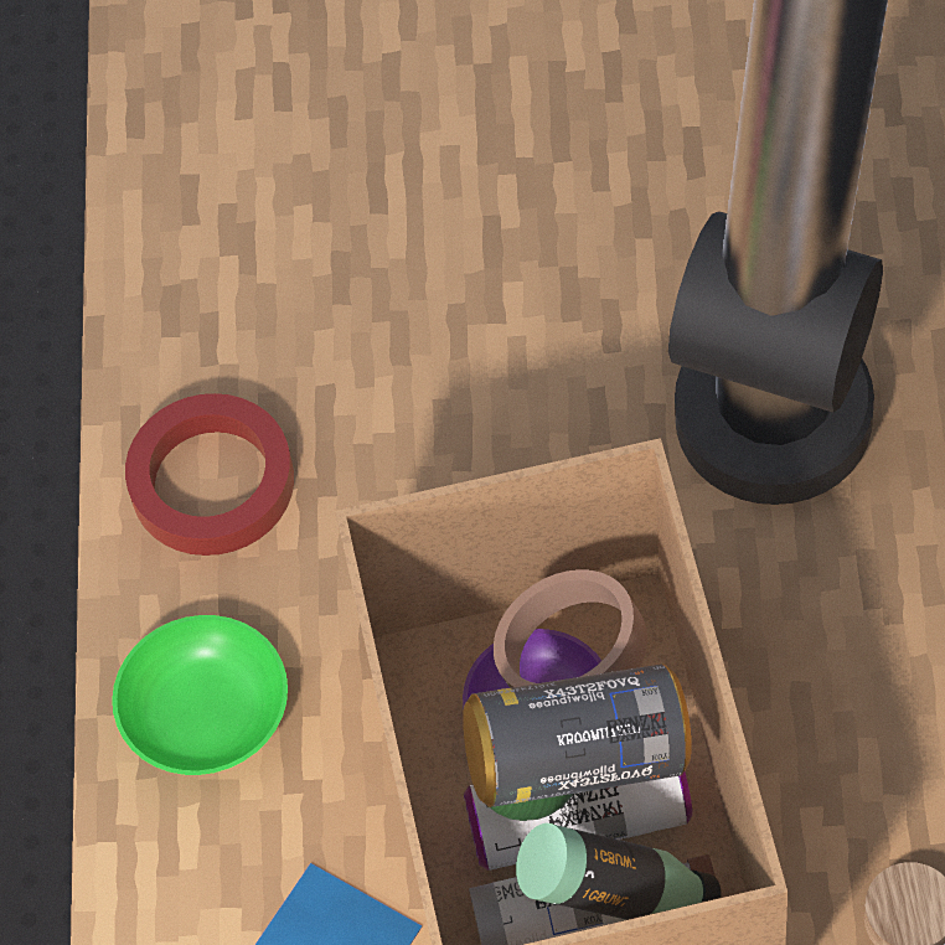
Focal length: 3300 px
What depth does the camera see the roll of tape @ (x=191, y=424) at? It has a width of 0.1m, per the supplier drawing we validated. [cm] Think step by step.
True size: about 10.0 cm (your figure)
Endpoints: (129, 494), (290, 454)
Size in the image = sqrt((290 - 129)^2 + (494 - 454)^2) = 166 px
Distance from the camera = focal length * true size / size in the image = 3300 * 10.0 / 166 = 198.8 cm
